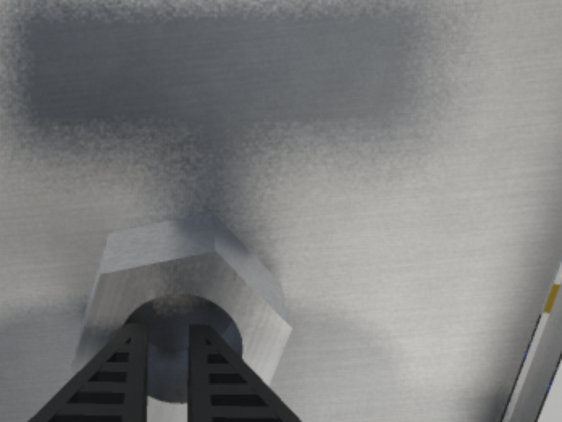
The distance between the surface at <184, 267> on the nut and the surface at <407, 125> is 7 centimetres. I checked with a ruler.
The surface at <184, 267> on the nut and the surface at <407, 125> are 7 centimetres apart.
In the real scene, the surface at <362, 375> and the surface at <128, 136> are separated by 10 centimetres, point to point.
